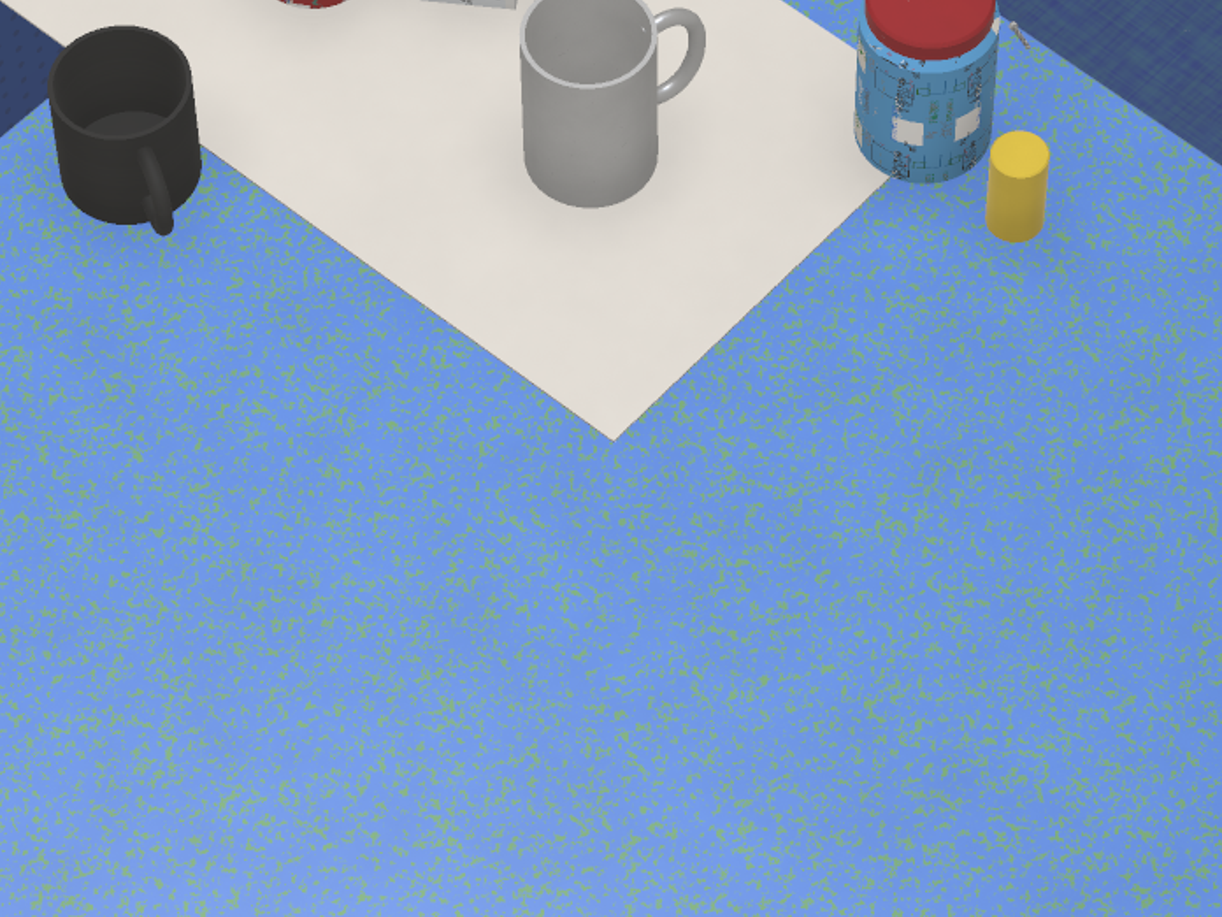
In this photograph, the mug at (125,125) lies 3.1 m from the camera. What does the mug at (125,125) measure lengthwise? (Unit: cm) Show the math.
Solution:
Distance from the camera = 310.0 cm (as stated)
Endpoints: (113, 28), (136, 223)
Apparent span = √((136 - 113)² + (223 - 28)²) = 196 px
Focal length ≈ 5500 px
Actual span = distance from the camera × apparent span / focal length = 310.0 × 196 / 5500 = 11.0 cm
